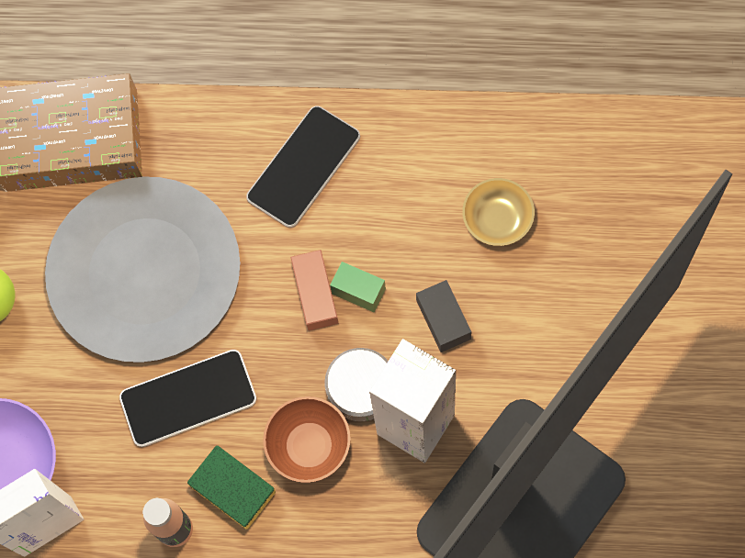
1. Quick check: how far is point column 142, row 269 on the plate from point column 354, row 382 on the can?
They're about 31 centimetres apart.
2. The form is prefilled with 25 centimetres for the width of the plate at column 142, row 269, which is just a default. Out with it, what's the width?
24 centimetres wide.
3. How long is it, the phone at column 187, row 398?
Estimated 16 centimetres.
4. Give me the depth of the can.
Looks like 189 centimetres.
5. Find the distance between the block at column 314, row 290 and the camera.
About 193 centimetres.
